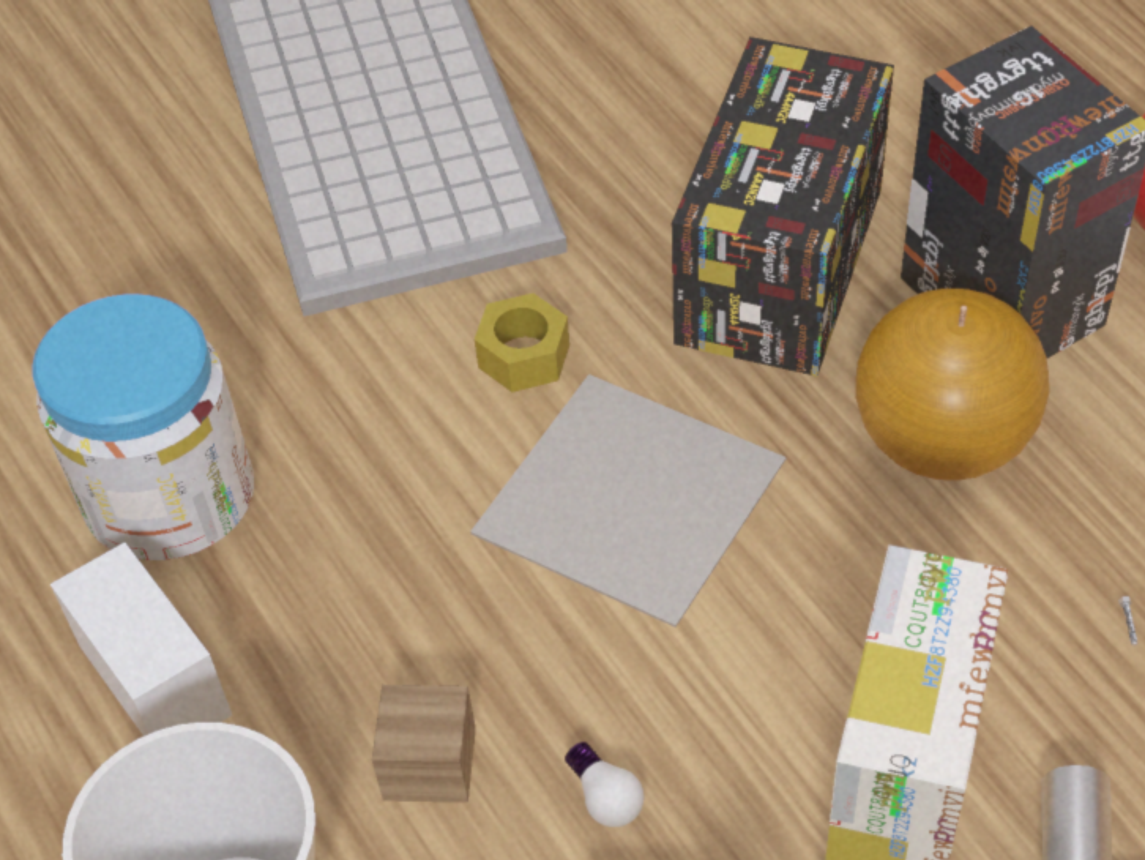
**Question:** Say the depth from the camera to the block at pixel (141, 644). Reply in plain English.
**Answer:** Looks like 77.6 centimetres.

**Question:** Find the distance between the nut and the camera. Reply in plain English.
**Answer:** It's about 92.2 centimetres away.

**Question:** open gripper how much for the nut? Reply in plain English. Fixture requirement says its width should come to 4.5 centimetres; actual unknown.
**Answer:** The nut: about 4.3 centimetres.

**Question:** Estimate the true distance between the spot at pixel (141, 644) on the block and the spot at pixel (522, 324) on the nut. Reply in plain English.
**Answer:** approx 24.6 centimetres

